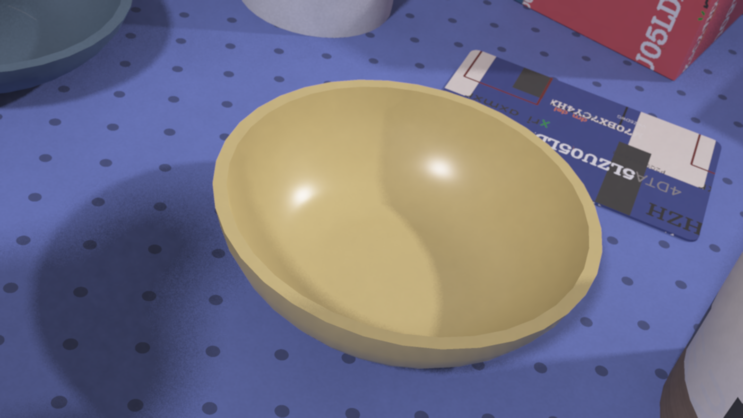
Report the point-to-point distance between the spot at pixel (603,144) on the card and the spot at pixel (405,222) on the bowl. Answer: About 81 mm
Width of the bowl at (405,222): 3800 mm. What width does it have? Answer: It looks closer to 87 mm, so I'd double-check that 3800 mm.
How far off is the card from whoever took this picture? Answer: About 297 mm
